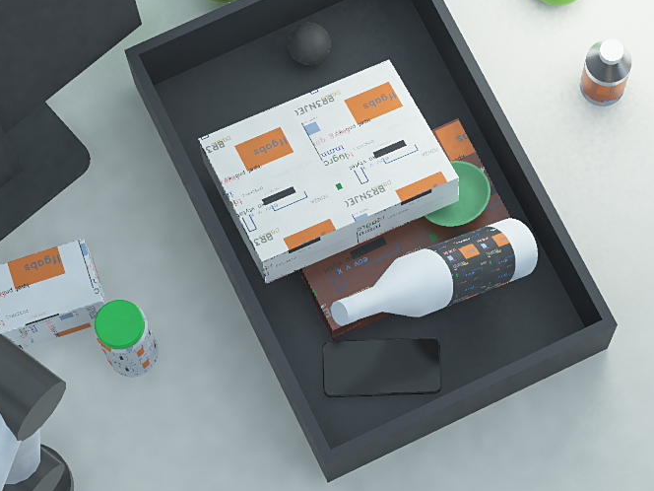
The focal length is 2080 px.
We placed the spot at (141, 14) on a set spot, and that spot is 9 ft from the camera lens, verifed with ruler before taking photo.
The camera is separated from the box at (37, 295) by 8 ft.
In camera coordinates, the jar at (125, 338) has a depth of 8 ft.
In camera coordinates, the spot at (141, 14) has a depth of 9 ft.
